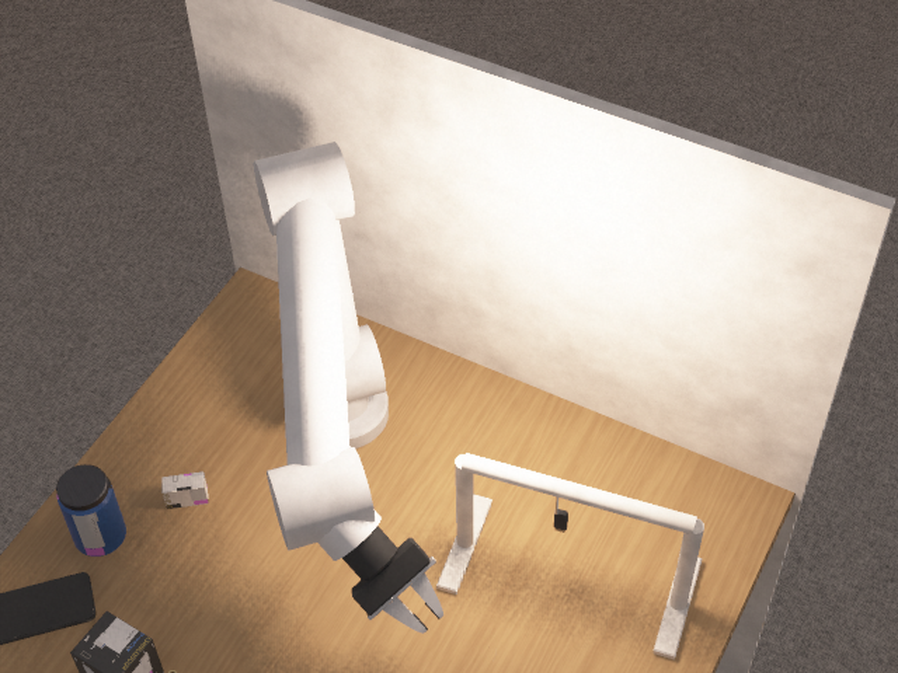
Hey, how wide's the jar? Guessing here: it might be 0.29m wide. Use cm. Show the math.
Depth ≈ 202.9 cm
Opposite edges: (65, 519), (117, 501)
Span in the image = sqrt((117 - 65)^2 + (519 - 501)^2) = 55 px
Focal length ≈ 1480 px
Actual span = depth * span in the image / focal length = 202.9 * 55 / 1480 = 7.5 cm
